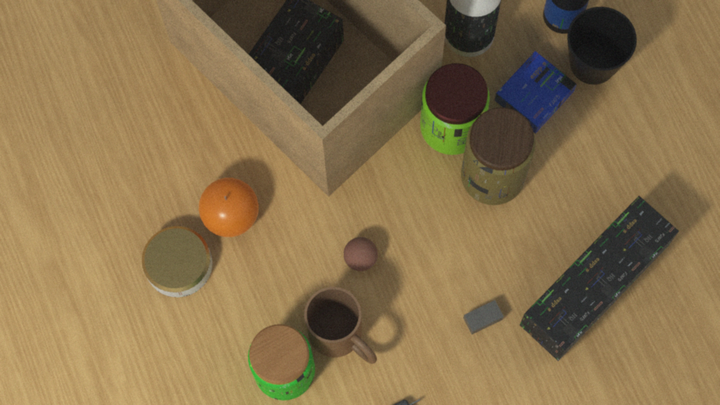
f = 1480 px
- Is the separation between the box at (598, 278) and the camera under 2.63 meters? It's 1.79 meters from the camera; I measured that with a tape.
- yes
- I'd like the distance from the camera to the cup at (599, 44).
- approximately 1.95 meters
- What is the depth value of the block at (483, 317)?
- approximately 1.83 meters
